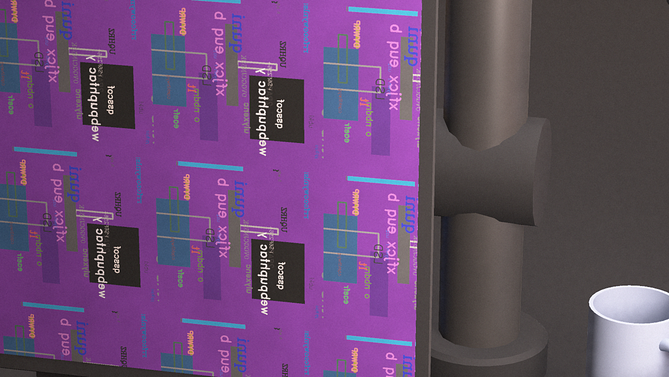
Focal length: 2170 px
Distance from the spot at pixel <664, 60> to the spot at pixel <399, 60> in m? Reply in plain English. Straight-line distance, the spot at pixel <399, 60> to the spot at pixel <664, 60>: 1.2 m.
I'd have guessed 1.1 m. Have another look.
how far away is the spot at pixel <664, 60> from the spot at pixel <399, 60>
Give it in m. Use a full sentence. The segment joining the spot at pixel <399, 60> and the spot at pixel <664, 60> has a length of 1.2 m.
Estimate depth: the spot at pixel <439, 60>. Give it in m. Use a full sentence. The spot at pixel <439, 60> has a depth from the camera of 2.5 m.
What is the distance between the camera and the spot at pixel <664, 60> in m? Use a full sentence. The range from the camera to the spot at pixel <664, 60> is 2.5 m.
